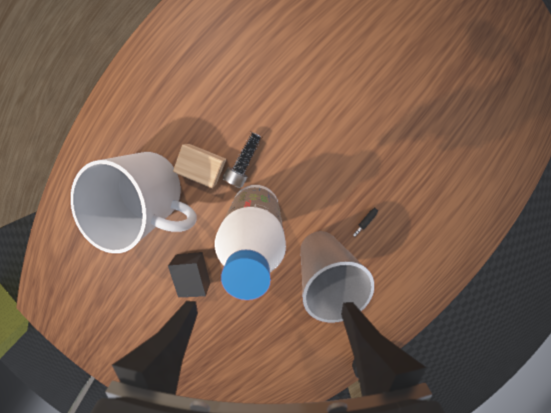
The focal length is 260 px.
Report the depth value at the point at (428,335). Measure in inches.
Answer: Approximately 59.8 inches
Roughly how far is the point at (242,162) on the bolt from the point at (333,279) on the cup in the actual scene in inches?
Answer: Approximately 6.8 inches
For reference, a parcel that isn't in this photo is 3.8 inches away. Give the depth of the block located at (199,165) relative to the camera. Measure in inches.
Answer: Approximately 10.6 inches
